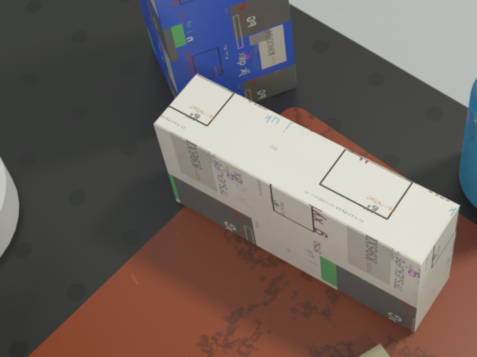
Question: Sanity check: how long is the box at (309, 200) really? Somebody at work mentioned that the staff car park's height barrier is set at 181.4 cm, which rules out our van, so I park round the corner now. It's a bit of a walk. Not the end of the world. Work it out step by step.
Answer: Depth: about 57.3 cm
Edges: (160, 115), (449, 275)
Size in pixels = sqrt((449 - 160)^2 + (275 - 115)^2) = 330 px
Focal length: about 1040 px
Actual size = depth * size in pixels / focal length = 57.3 * 330 / 1040 = 18.2 cm
